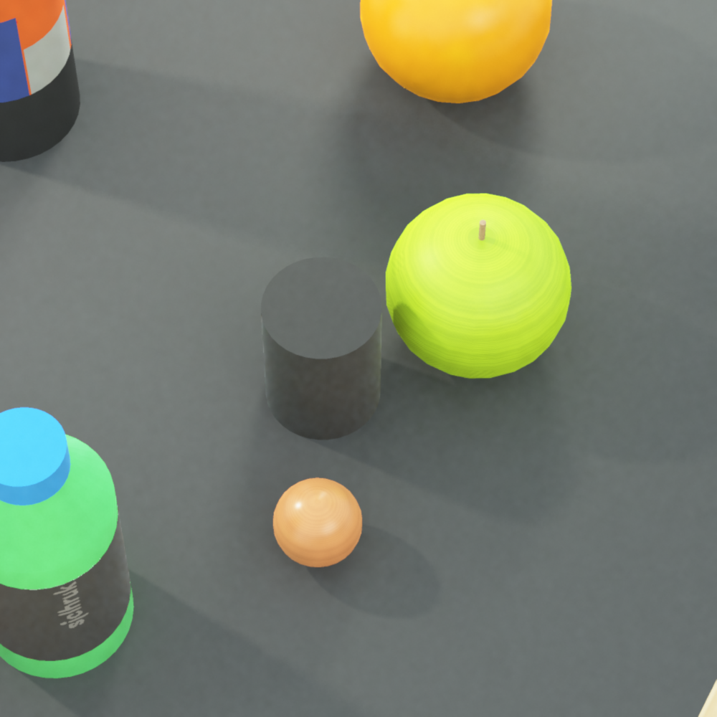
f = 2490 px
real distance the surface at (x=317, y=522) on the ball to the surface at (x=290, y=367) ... 6 cm
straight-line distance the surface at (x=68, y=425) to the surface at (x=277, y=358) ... 10 cm
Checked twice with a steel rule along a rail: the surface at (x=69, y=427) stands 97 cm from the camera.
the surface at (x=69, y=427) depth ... 97 cm
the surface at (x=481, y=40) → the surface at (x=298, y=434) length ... 18 cm
